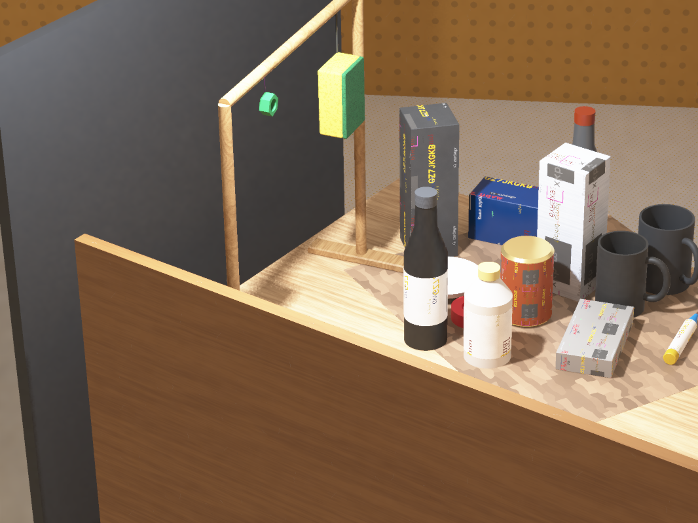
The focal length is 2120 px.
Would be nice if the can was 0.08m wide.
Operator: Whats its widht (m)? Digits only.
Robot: 0.07
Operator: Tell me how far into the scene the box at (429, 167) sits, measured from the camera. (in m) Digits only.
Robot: 3.05
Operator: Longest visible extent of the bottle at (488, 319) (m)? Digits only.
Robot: 0.15
